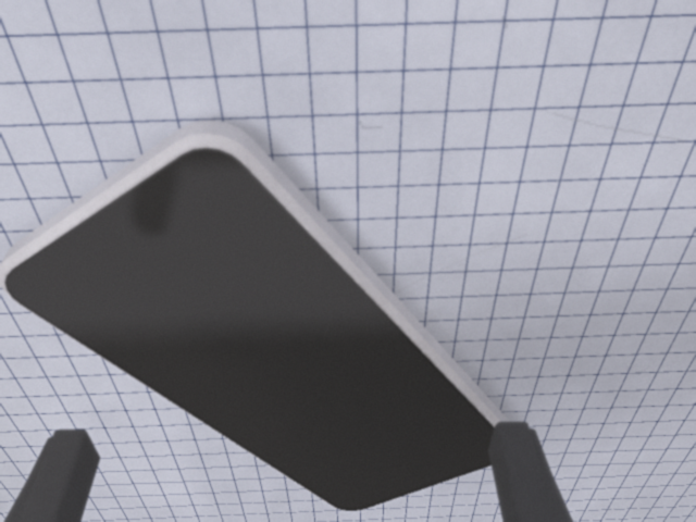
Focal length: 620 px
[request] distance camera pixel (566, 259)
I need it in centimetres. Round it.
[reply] It's roughly 15cm from the lens.
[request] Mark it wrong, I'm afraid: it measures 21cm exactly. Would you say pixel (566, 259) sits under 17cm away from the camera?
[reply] No.
